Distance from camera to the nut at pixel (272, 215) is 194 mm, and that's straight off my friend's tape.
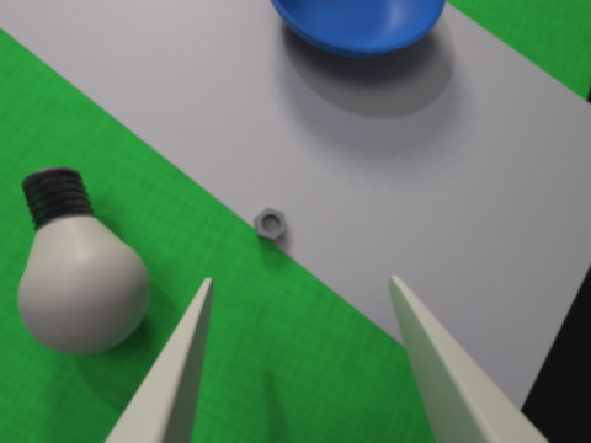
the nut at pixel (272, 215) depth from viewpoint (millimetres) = 194
